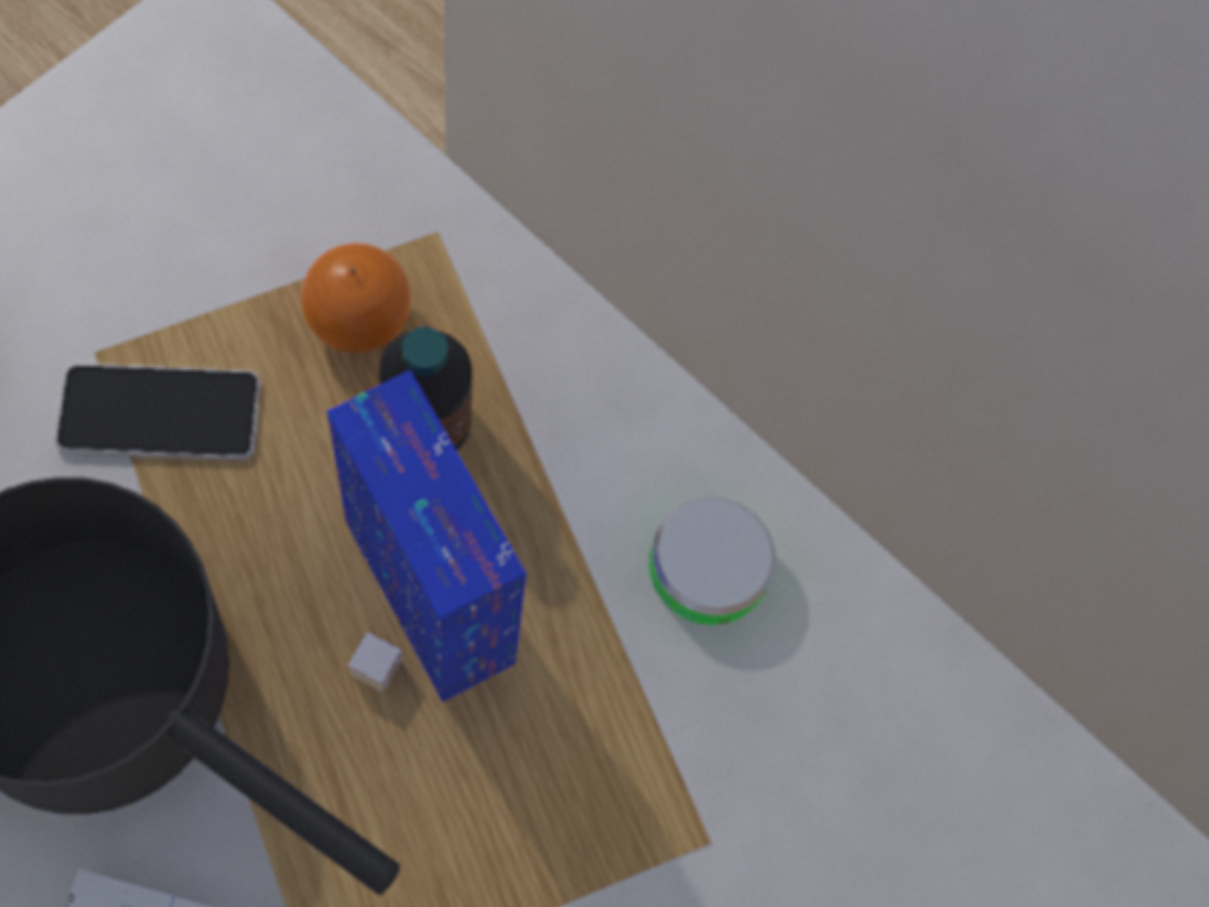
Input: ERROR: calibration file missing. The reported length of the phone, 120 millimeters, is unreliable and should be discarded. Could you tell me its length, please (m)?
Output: 0.14
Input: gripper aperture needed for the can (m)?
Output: 0.09
